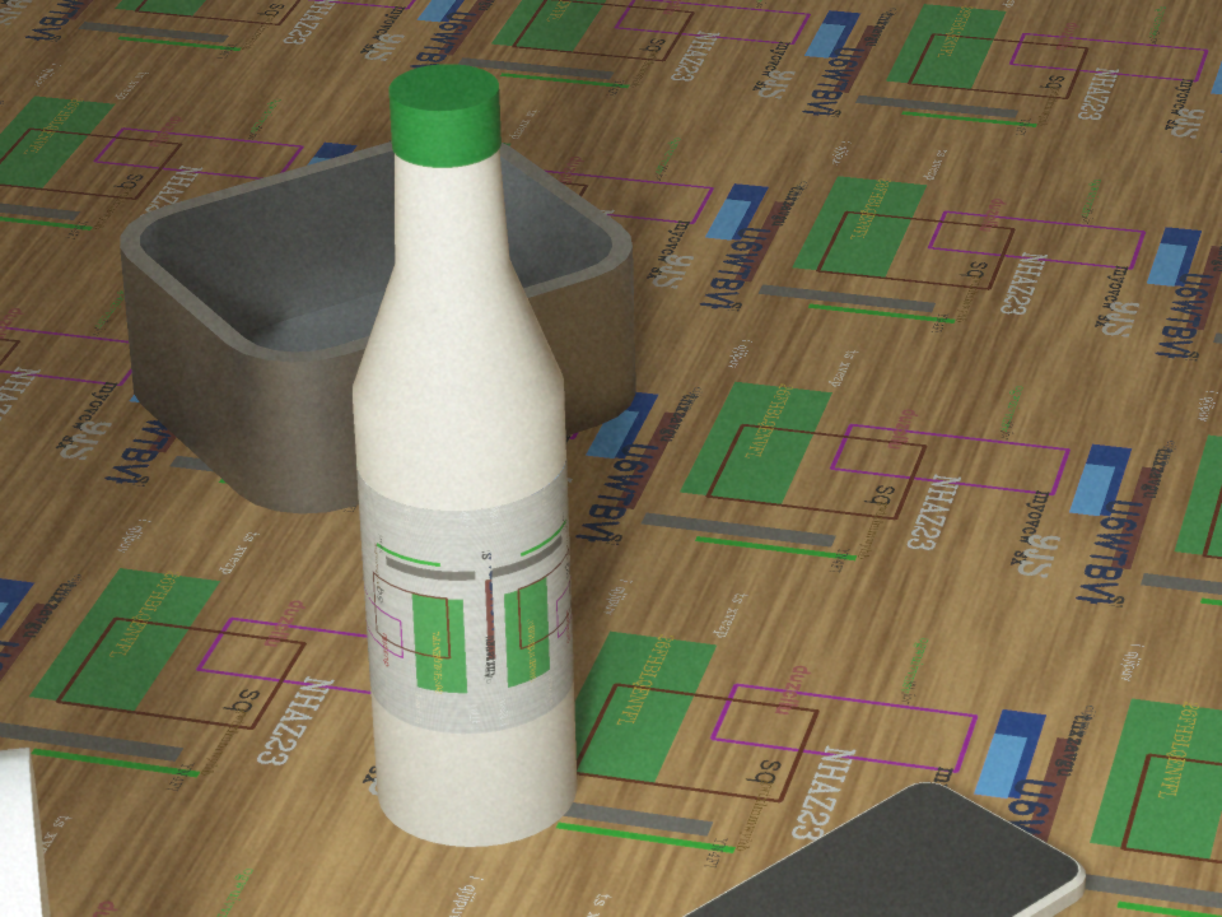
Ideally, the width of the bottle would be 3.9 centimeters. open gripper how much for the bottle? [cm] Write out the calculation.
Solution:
Depth: about 114.5 cm
Edge pixels: (357, 460), (565, 449)
Size in the image = sqrt((565 - 357)^2 + (460 - 449)^2) = 208 px
Focal length: about 4060 px
True size = depth * size in the image / focal length = 114.5 * 208 / 4060 = 5.9 cm
